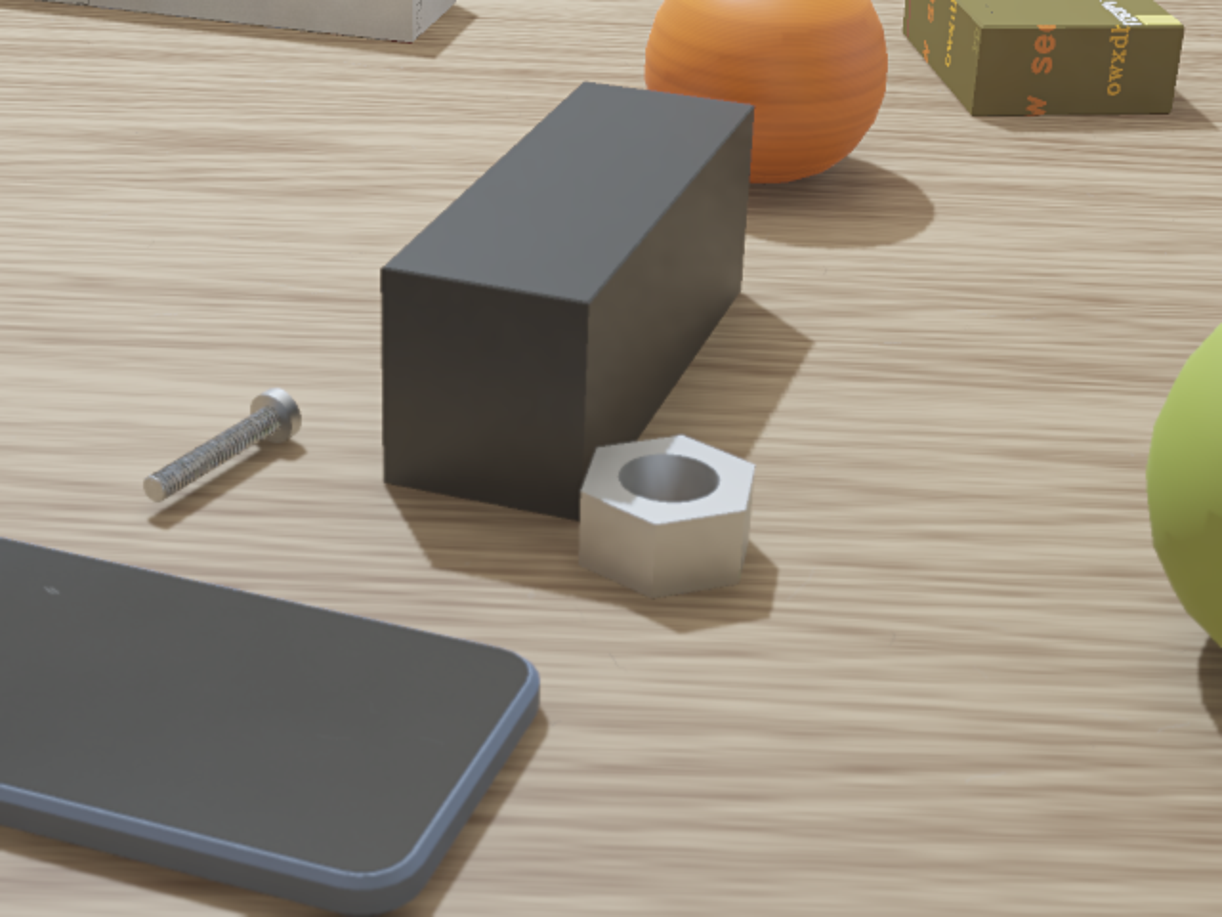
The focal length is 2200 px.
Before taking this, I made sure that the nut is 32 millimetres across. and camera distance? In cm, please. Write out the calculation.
Real size ≈ 3.2 cm (from the question)
Edges: (580, 514), (750, 521)
Size in pixels = sqrt((750 - 580)^2 + (521 - 514)^2) = 170 px
Depth = focal length * real size / size in pixels = 2200 * 3.2 / 170 = 41.4 cm
